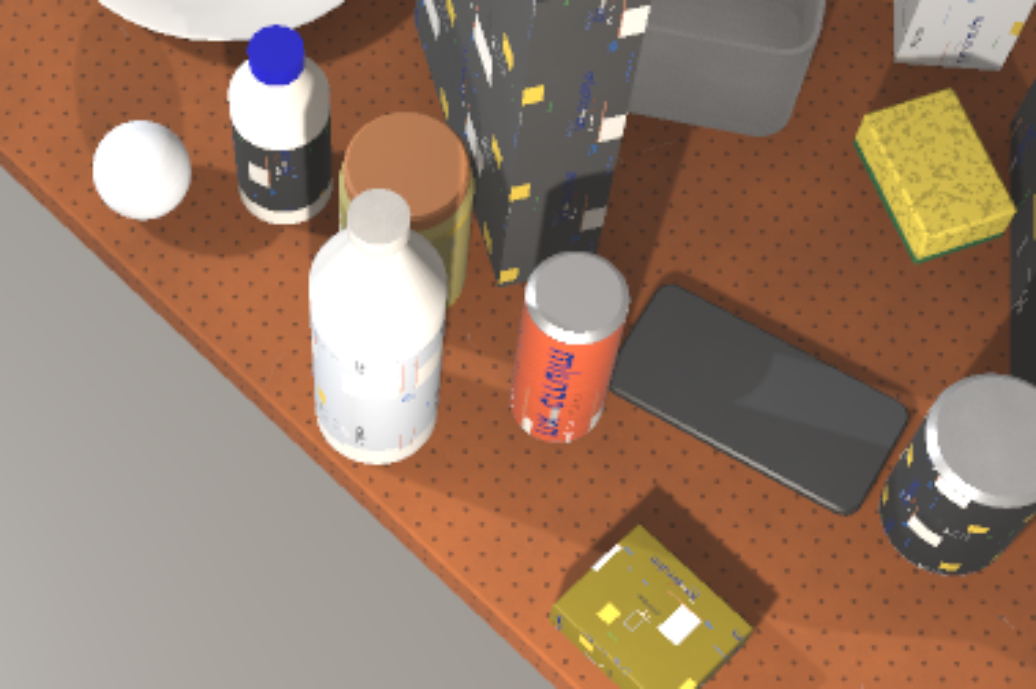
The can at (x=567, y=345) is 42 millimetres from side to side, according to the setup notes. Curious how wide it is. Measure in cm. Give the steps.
Physical size ≈ 4.2 cm (your figure)
No estimate is needed, so the answer is 4.2 cm.
